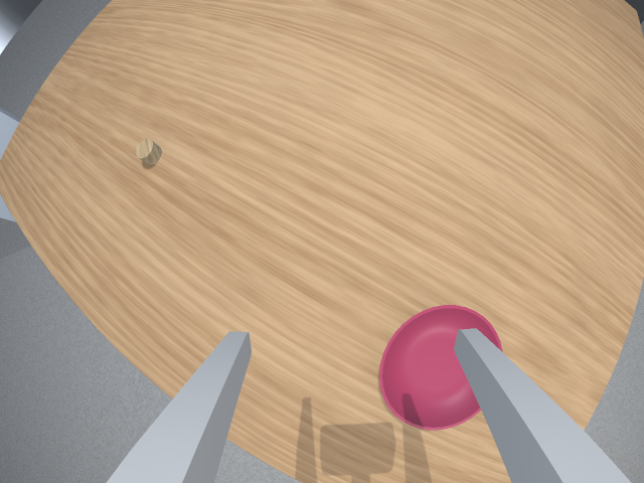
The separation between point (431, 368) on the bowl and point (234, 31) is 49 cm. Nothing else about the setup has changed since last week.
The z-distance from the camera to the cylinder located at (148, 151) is 31 cm.
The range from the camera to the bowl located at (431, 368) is 27 cm.
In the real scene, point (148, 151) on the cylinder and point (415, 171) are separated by 30 cm, point to point.
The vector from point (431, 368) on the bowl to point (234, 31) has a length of 49 cm.
